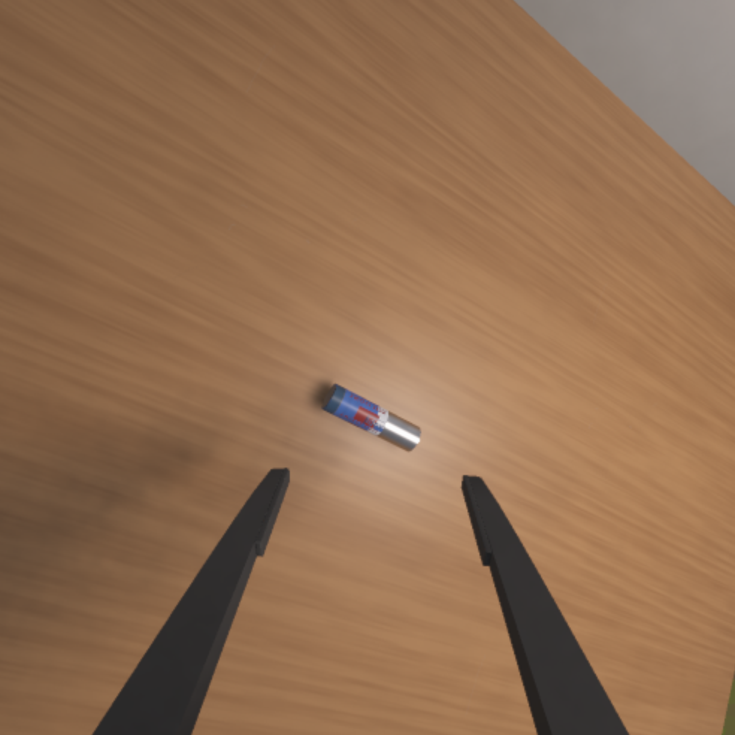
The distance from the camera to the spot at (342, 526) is 0.24 metres.
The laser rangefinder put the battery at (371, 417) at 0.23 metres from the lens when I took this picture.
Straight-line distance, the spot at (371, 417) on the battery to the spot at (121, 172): 0.2 metres.
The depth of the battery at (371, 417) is 0.23 metres.
